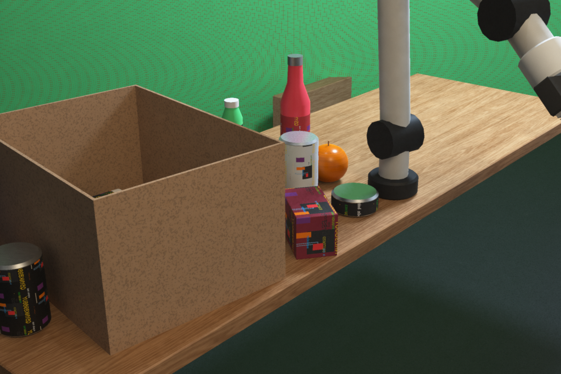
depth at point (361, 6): 389.9 centimetres.
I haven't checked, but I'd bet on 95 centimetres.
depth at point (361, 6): 389.9 centimetres.
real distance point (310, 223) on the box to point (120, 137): 39.7 centimetres.
